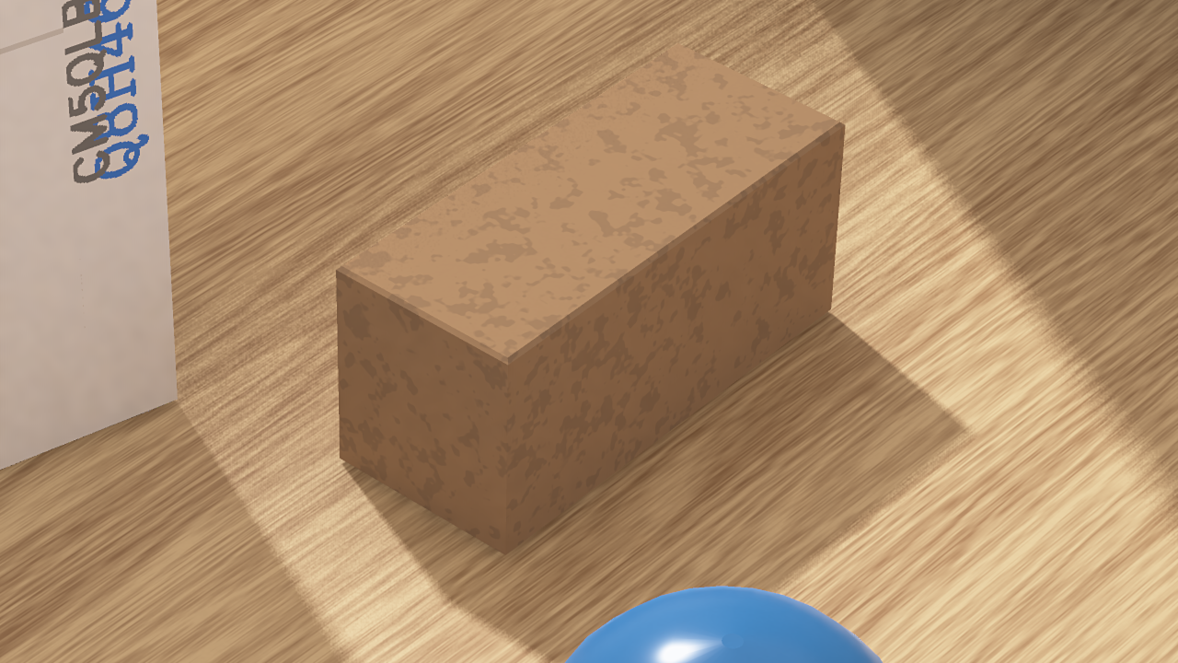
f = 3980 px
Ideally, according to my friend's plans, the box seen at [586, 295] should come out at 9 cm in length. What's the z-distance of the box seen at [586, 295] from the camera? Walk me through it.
True size ≈ 11.3 cm
Endpoints: (351, 464), (818, 112)
Size in the image = √((818 - 351)² + (464 - 112)²) = 585 px
Depth = focal length × true size / size in the image = 3980 × 11.3 / 585 = 76.9 cm
